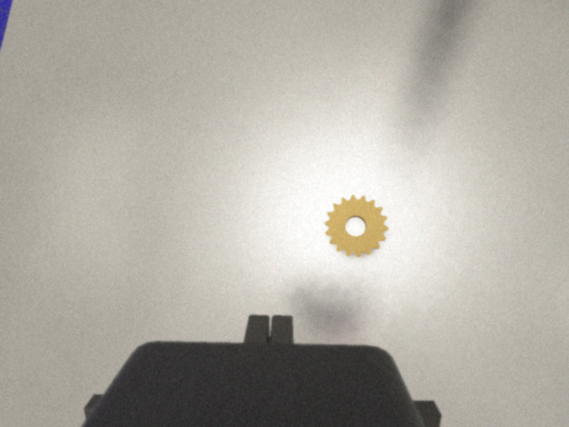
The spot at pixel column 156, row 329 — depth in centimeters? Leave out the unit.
25.3
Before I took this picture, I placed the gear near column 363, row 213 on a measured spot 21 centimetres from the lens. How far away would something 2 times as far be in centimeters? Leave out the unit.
42
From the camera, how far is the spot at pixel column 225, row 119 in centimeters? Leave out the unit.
24.9
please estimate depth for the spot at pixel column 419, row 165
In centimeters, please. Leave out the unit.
21.9
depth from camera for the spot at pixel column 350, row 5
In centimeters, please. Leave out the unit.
24
